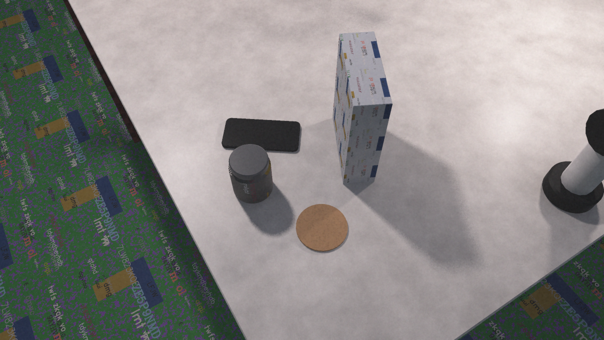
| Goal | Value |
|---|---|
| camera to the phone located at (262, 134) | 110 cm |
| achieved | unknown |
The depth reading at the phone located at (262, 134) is 95.8 cm.
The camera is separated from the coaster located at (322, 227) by 84.5 cm.
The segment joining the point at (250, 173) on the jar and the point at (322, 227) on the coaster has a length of 16.4 cm.
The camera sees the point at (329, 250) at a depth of 82.2 cm.
